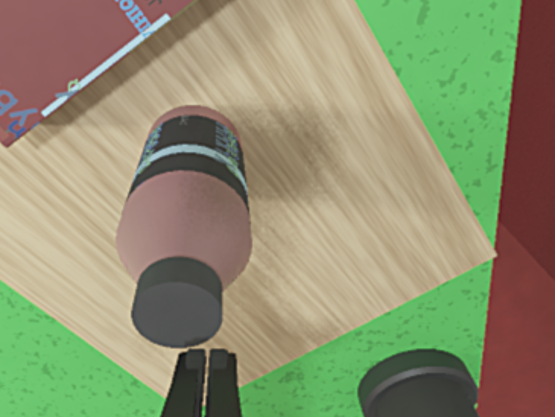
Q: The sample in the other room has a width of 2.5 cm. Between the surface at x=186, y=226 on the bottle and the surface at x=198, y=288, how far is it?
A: approx. 2.6 cm
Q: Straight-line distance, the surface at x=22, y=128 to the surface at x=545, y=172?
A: approx. 87.6 cm
